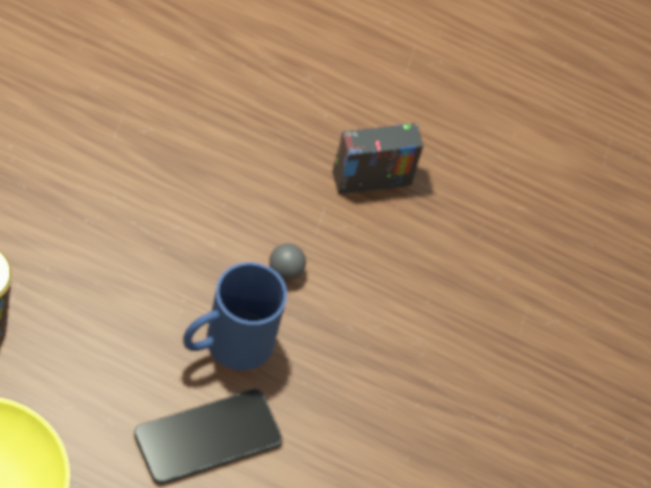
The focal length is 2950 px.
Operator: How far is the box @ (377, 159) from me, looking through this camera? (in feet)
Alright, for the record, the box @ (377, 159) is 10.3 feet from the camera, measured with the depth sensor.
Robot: 10.3 feet
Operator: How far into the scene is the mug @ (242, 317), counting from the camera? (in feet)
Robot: Approx. 10.1 feet
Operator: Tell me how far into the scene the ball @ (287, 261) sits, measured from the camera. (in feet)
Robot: Approx. 10.2 feet
